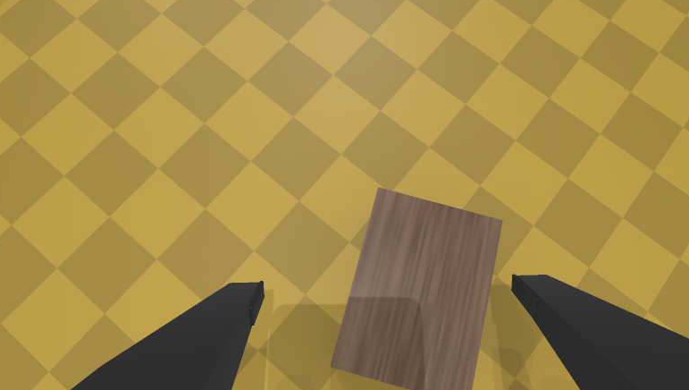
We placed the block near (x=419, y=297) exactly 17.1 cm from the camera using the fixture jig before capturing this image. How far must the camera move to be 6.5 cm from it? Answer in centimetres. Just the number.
10.6
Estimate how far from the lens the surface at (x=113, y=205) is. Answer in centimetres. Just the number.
21.6
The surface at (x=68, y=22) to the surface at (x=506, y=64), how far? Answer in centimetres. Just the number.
22
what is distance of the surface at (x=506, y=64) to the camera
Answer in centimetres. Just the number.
24
